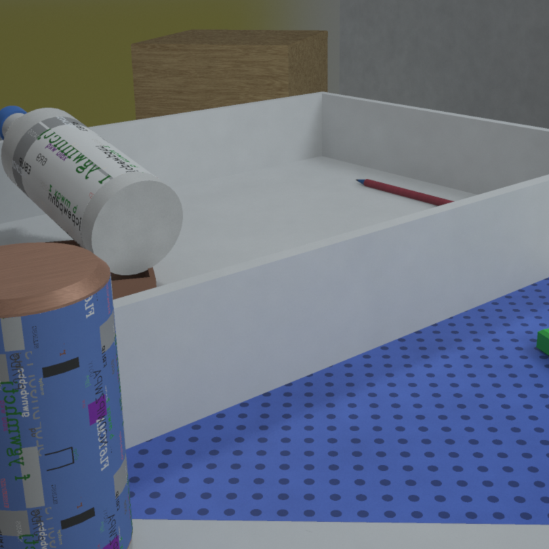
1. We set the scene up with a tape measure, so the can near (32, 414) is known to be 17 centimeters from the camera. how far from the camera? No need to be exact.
17 centimeters.
